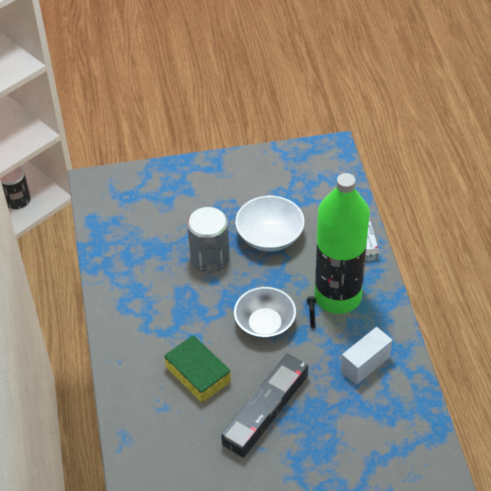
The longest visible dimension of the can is 0.13 m.
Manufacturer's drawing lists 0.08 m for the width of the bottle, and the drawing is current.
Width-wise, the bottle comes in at 0.08 m.
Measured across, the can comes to 0.07 m.
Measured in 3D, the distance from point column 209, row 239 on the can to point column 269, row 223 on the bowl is 0.18 m.
